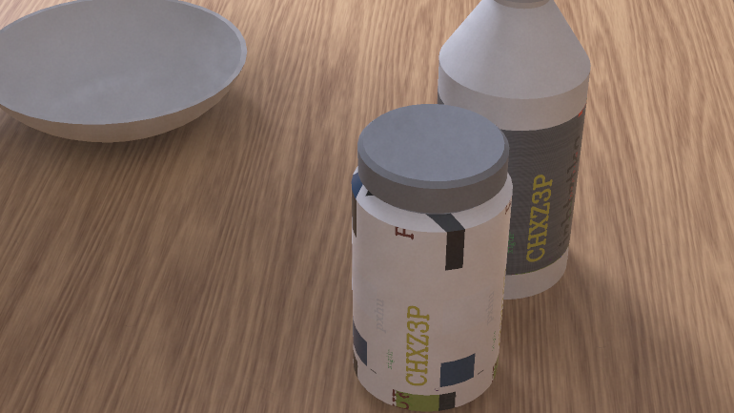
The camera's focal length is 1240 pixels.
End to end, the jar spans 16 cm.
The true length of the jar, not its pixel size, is 16 cm.
